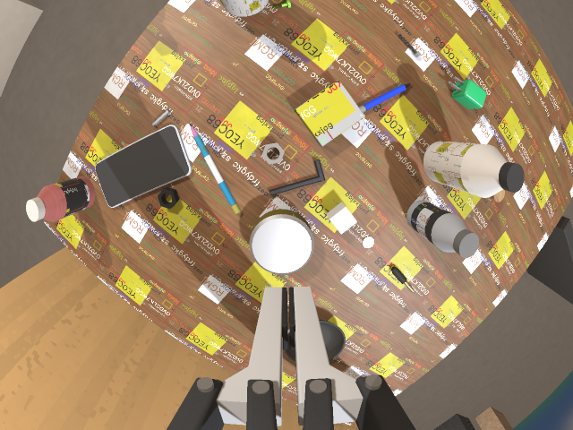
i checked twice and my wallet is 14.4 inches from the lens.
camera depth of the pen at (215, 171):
13.7 inches
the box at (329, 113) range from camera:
12.4 inches
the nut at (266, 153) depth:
13.3 inches
